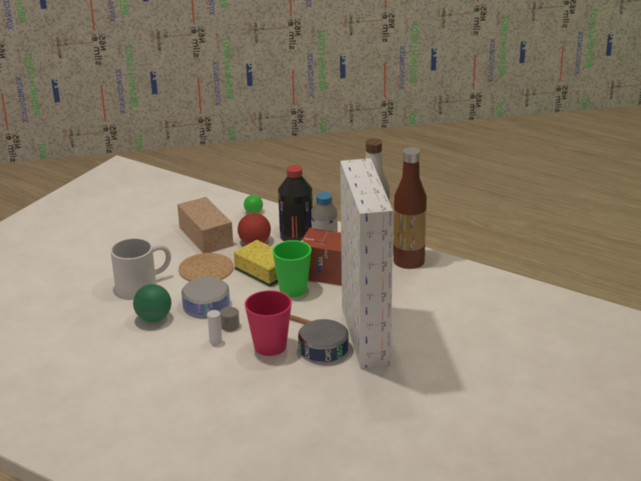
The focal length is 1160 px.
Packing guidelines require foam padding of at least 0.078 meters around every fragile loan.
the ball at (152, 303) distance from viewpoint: 2 meters
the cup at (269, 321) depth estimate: 1.9 meters
